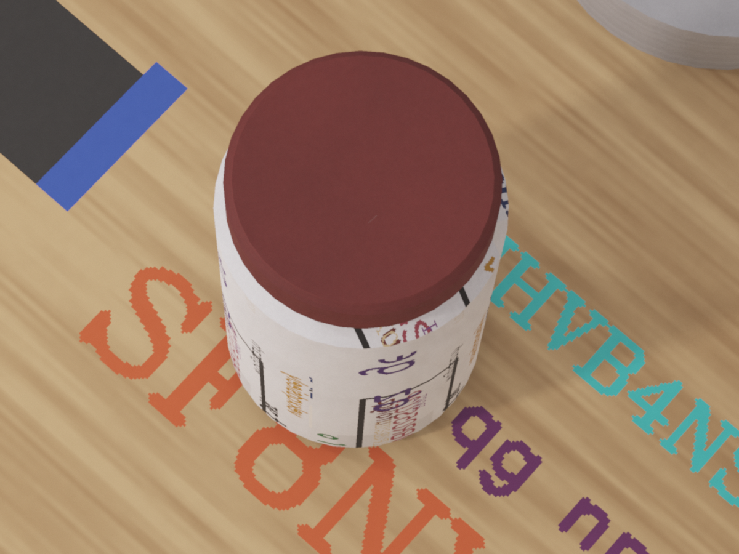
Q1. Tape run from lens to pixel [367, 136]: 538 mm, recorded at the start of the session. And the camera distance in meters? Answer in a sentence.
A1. The depth is 0.538 metres.

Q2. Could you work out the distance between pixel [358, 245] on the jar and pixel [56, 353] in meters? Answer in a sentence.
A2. It comes to 0.135 metres.

